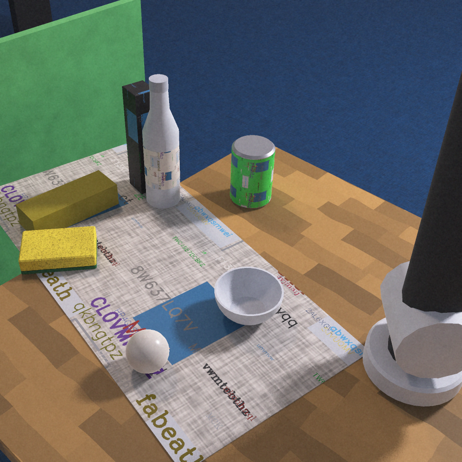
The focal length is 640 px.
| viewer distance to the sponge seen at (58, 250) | 0.982 meters |
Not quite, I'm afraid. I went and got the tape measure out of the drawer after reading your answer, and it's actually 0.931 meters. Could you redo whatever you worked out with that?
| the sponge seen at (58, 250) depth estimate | 0.931 meters |
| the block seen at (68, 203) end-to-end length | 0.162 meters |
